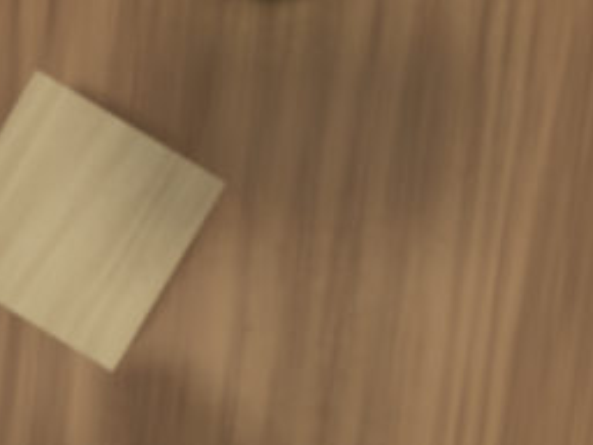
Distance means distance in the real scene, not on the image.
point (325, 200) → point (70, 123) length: 8.5 cm
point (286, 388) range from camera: 23.5 cm
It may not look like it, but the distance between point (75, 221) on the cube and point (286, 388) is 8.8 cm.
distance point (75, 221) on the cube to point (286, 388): 8.8 cm
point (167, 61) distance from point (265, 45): 2.8 cm
